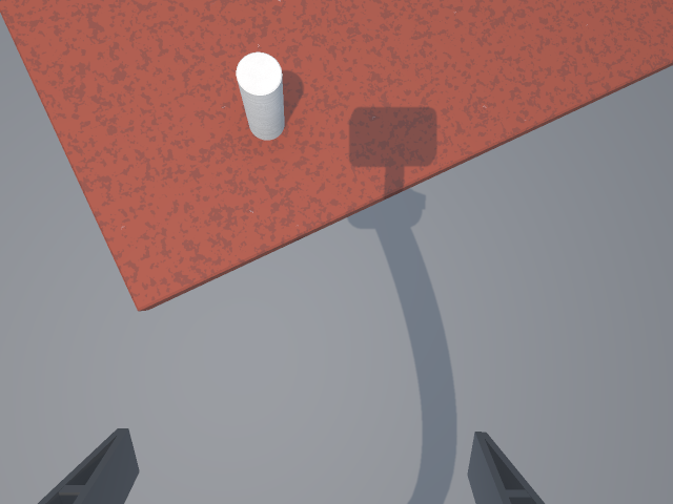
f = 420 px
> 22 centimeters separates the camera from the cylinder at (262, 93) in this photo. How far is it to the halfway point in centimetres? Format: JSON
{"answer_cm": 11}
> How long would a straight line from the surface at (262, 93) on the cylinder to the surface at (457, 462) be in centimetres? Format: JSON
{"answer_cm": 77.4}
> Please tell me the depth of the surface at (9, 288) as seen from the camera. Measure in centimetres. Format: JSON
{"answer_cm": 72.9}
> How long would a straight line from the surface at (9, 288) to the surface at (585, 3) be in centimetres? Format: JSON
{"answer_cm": 88.9}
